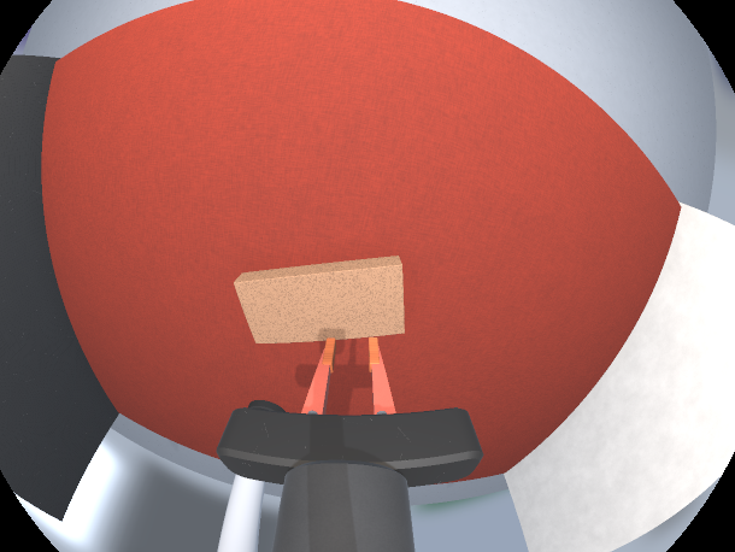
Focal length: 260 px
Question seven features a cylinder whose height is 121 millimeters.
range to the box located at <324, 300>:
327 millimeters
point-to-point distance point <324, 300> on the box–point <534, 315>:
368 millimeters
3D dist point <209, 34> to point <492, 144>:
419 millimeters
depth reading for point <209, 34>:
188 millimeters
